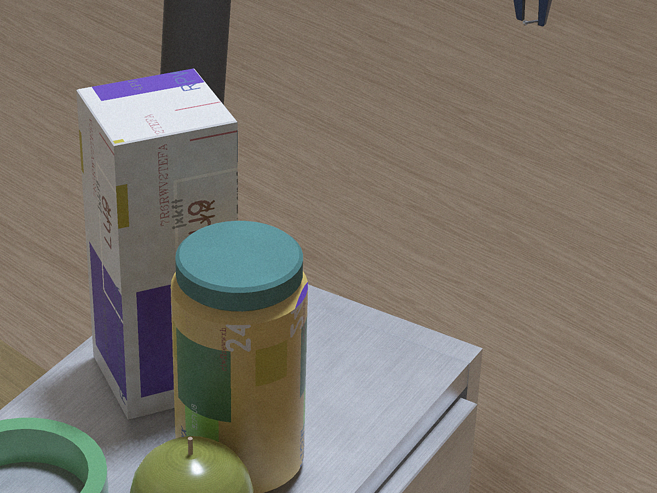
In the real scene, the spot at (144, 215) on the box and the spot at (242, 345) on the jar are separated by 9.9 centimeters, point to point.
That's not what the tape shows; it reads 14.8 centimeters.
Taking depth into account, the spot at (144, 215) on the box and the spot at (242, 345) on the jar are 14.8 centimeters apart.
